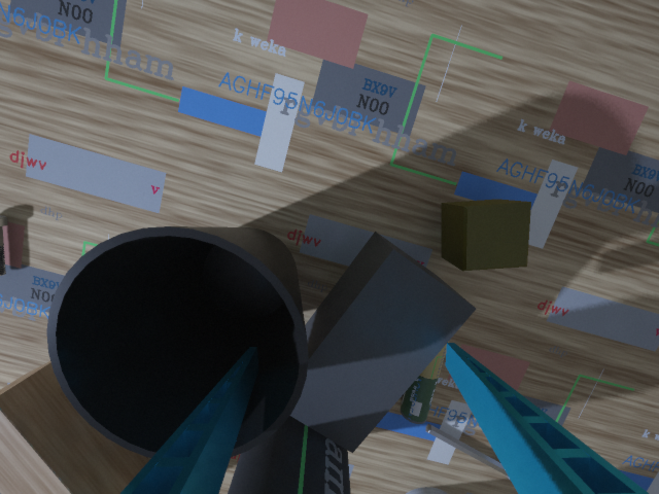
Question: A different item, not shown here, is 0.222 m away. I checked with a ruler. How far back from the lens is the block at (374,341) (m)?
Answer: 0.149

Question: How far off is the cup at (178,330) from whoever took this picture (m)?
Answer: 0.164

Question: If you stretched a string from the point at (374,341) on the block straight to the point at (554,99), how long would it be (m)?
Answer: 0.176

